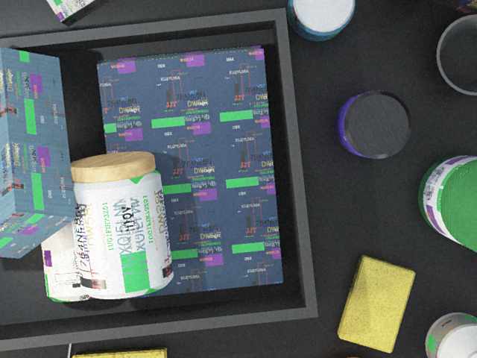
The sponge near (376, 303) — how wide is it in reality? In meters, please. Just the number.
0.06
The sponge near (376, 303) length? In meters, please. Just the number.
0.09
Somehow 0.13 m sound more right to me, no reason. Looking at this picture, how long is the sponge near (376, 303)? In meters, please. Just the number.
0.09
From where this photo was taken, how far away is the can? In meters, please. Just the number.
1.3
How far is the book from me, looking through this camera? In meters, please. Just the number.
1.33
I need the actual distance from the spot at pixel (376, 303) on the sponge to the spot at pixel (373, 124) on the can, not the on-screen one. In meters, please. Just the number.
0.21
